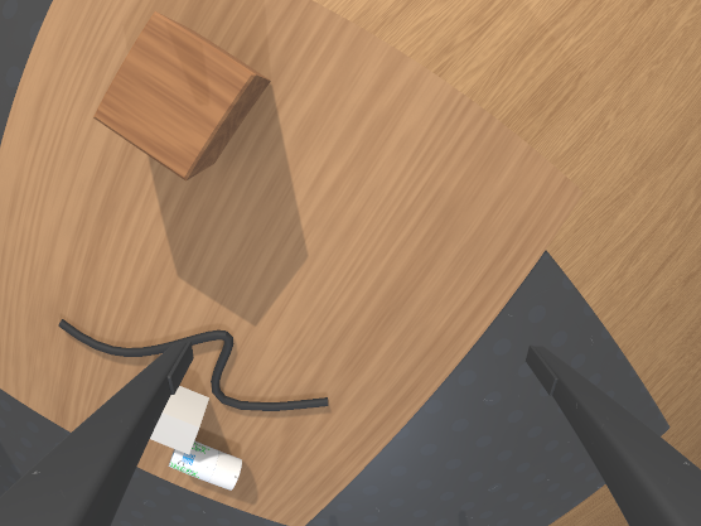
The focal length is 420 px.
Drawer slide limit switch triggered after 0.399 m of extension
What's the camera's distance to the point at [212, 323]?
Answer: 0.243 m
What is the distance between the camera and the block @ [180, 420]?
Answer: 0.234 m
